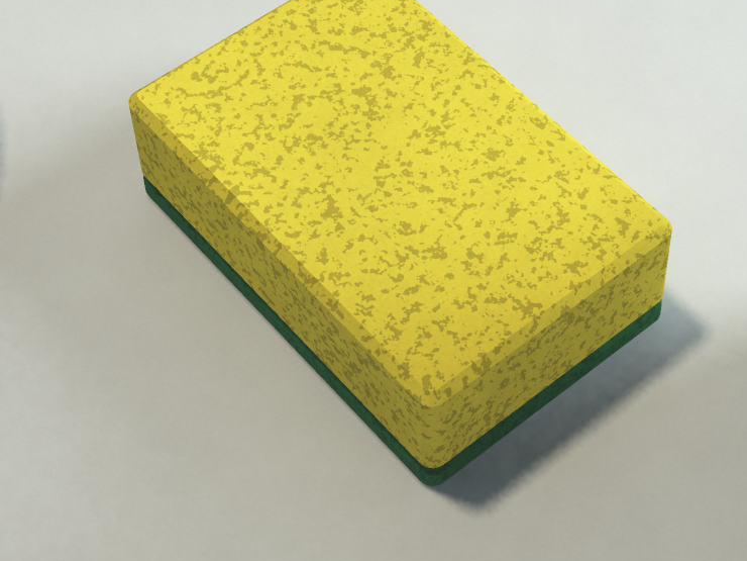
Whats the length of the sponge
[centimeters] Along its longest axis, the sponge measures 10.4 centimeters.
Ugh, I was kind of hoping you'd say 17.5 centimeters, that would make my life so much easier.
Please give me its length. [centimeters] Along its longest axis, the sponge measures 10.4 centimeters.
